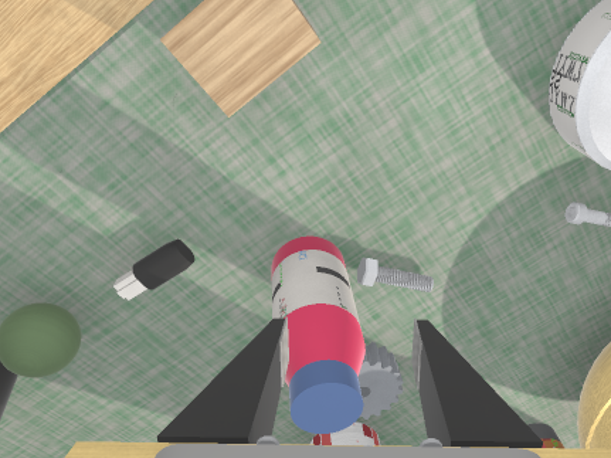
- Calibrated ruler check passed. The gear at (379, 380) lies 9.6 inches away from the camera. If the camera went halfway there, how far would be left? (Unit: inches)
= 4.8
